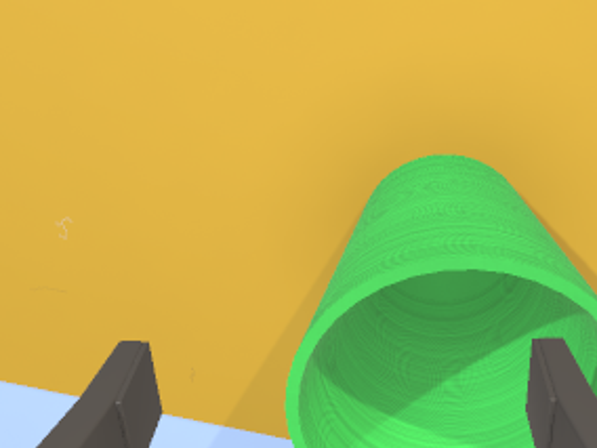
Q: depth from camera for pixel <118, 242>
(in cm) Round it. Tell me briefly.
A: Roughly 27 centimeters from the viewpoint.
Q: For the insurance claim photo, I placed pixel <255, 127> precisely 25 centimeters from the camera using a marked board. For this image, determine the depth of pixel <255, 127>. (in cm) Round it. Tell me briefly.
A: 25 centimeters.
